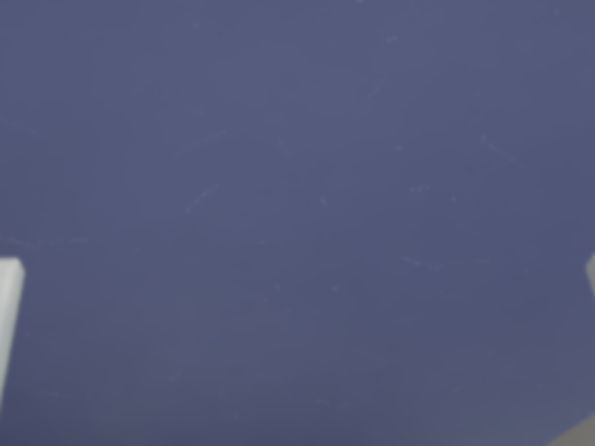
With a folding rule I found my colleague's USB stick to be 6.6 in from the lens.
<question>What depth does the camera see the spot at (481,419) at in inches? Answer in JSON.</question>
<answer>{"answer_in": 28.4}</answer>
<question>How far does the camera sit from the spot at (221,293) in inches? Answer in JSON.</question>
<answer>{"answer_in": 18.9}</answer>
